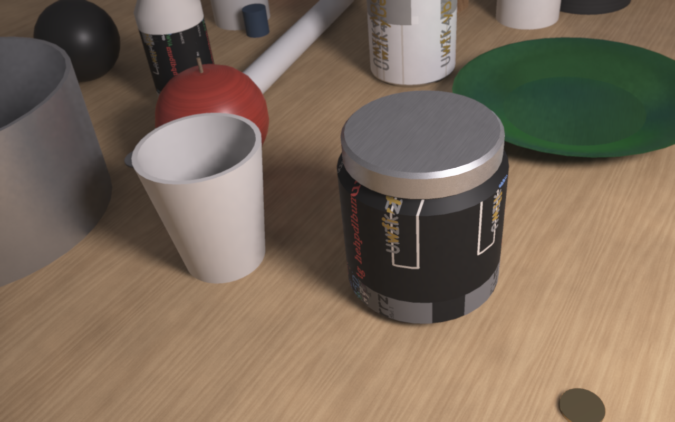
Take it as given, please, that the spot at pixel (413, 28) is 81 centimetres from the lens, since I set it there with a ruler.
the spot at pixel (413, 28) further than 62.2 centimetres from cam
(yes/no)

Yes

